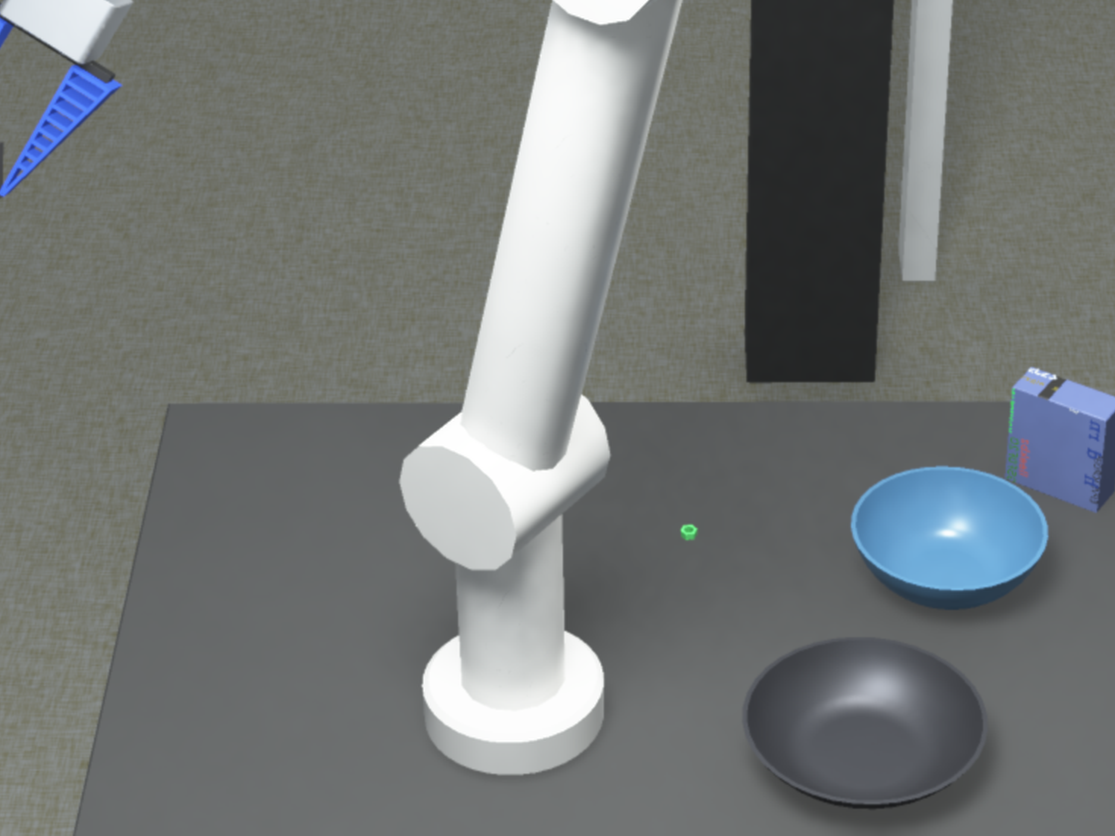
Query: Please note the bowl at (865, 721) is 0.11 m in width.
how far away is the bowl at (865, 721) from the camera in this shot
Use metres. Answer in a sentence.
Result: That's 1.39 m.
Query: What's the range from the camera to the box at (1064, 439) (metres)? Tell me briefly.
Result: 1.51 m from the camera.
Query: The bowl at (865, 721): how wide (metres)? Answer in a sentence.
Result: The stated value is 0.11 m.
